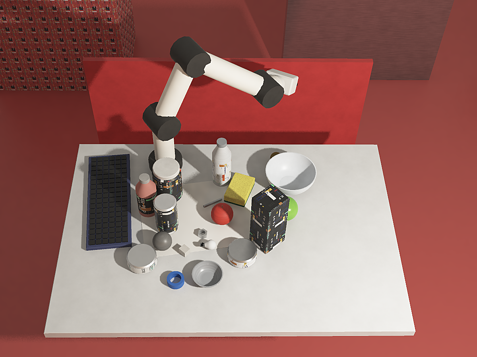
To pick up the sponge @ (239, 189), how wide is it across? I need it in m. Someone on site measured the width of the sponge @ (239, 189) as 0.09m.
0.09
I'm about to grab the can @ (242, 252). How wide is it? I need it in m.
0.11
